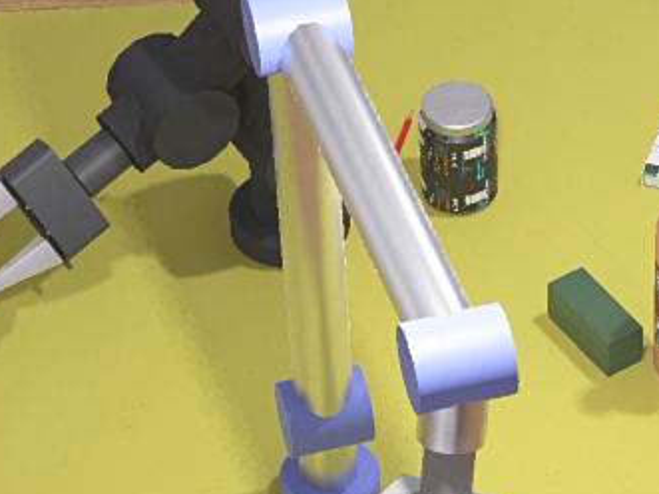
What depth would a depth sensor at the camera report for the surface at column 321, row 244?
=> 10.2 feet
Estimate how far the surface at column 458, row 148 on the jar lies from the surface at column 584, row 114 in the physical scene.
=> 0.8 feet
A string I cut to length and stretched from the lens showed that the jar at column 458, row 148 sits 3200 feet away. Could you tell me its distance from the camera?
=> I think there's been a mix-up: it looks like 11.7 feet, not 3200 feet.
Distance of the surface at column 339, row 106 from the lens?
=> 9.4 feet
